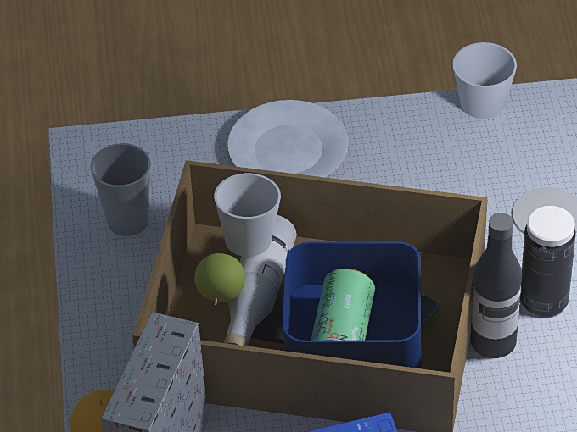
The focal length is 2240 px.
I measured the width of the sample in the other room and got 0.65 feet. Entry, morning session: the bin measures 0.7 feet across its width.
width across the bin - 0.7 feet.
